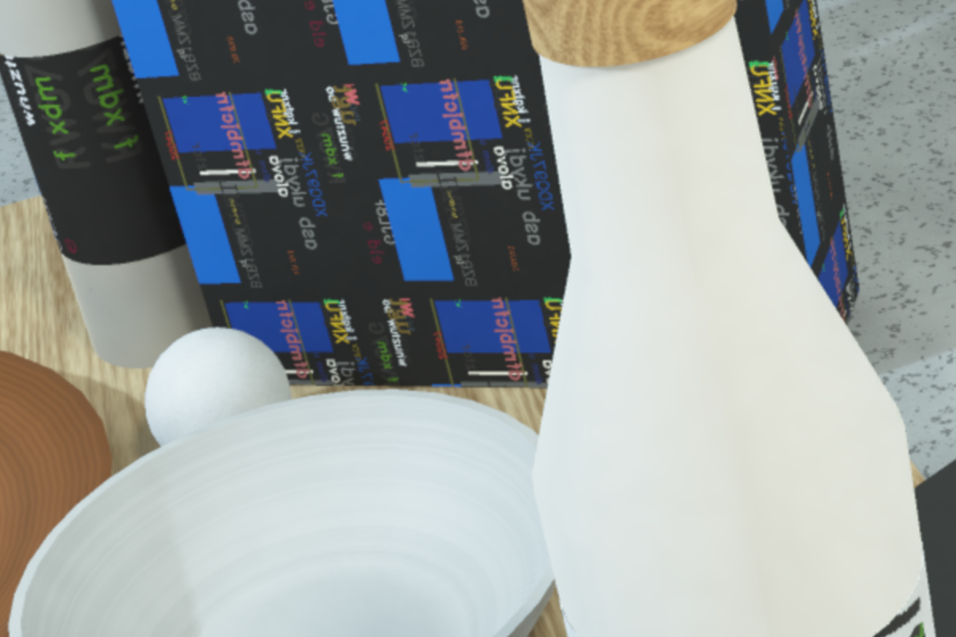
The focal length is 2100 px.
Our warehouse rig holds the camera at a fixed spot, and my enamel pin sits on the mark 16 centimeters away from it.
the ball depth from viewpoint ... 60.5 centimeters
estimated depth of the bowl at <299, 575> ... 56.8 centimeters
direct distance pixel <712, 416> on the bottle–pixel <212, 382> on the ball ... 30.8 centimeters
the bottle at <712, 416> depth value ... 31.1 centimeters
